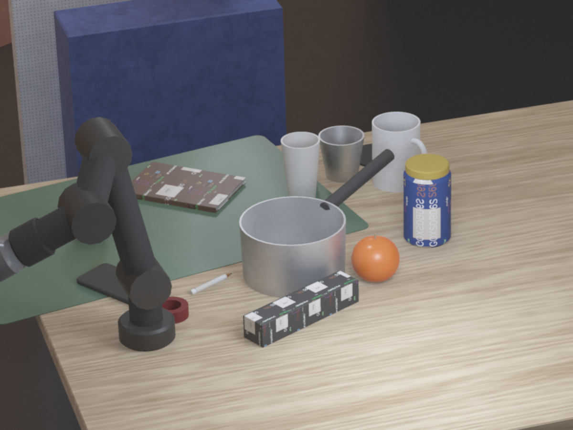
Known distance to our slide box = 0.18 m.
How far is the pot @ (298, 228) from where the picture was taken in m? 3.72
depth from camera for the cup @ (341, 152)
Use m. 3.92
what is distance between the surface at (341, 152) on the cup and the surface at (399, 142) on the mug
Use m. 0.11
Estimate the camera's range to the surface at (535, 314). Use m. 3.53
